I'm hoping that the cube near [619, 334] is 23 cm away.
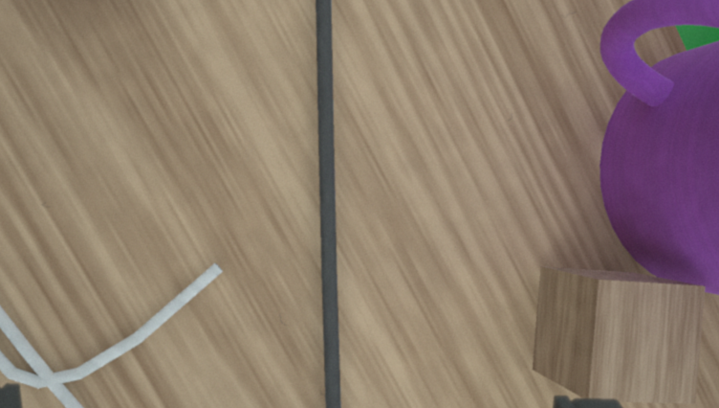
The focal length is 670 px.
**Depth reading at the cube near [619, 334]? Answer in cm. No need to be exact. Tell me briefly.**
Estimated at 21 cm.

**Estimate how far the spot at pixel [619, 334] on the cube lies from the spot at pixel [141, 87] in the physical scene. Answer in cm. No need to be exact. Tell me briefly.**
Somewhere around 17 cm.

